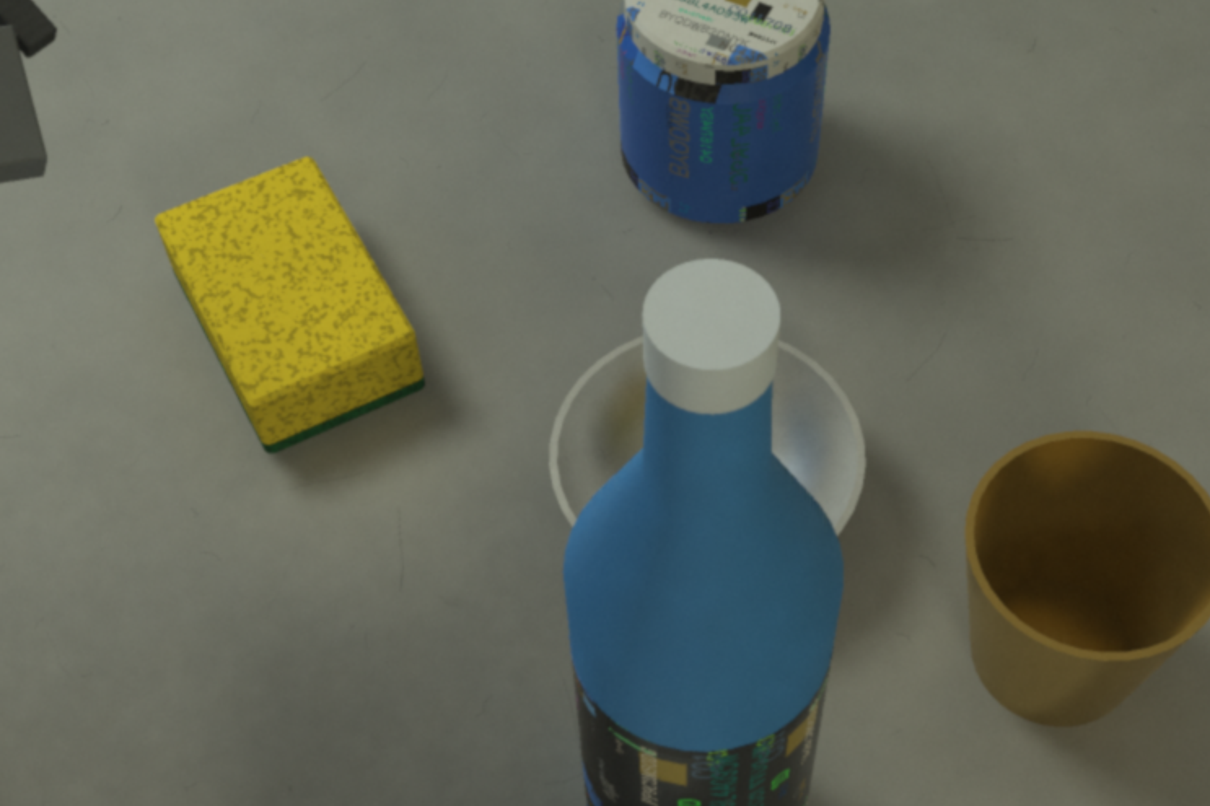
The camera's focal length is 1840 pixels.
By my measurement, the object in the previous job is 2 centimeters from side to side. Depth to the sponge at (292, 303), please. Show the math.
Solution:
True span ≈ 7.1 cm
Edges: (210, 341), (372, 260)
Span in the image = √((372 - 210)² + (341 - 260)²) = 181 px
Depth = focal length × true span / span in the image = 1840 × 7.1 / 181 = 72.2 cm
